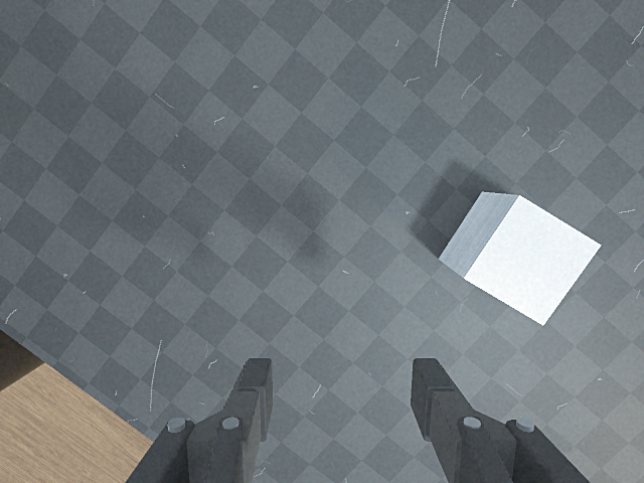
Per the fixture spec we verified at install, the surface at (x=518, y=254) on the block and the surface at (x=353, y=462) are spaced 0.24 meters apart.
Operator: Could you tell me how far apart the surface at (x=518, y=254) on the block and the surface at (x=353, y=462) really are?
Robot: 0.24 meters
